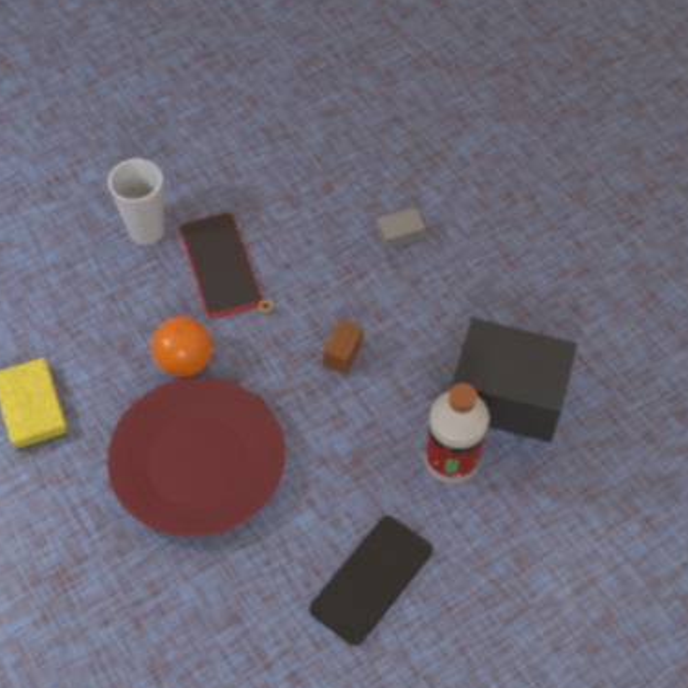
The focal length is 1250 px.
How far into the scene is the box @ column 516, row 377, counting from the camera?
5 ft from the camera.
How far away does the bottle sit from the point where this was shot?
The bottle sits about 4 ft away.
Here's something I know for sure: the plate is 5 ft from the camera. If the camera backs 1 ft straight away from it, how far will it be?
That comes to 6 ft.
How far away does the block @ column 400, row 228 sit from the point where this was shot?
5 ft from the camera.
